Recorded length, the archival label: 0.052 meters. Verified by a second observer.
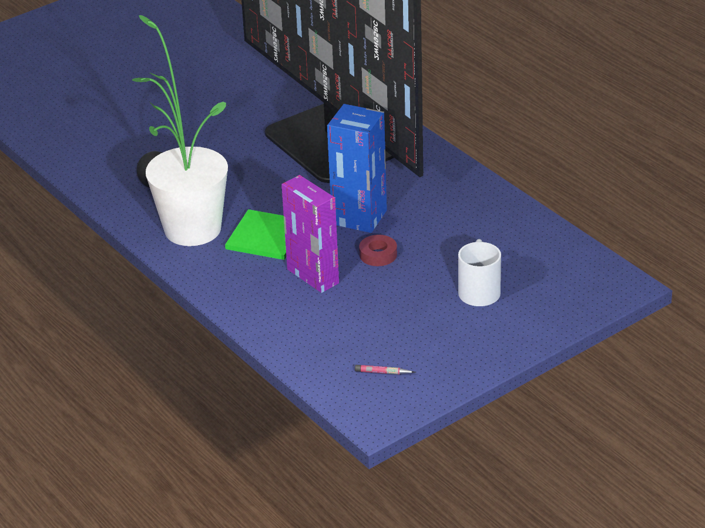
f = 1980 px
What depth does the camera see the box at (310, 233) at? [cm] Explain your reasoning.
Real size ≈ 18.5 cm
Opposite edges: (307, 180), (314, 287)
Size in pixels = √((314 − 307)² + (287 − 180)²) = 107 px
Distance = focal length × real size ÷ size in pixels = 1980 × 18.5 ÷ 107 = 342.3 cm
